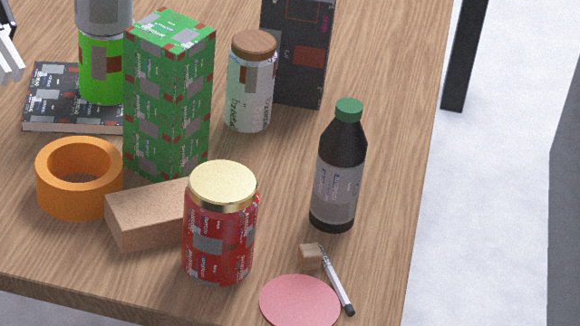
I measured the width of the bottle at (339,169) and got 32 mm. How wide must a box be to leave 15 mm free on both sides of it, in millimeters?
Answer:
62
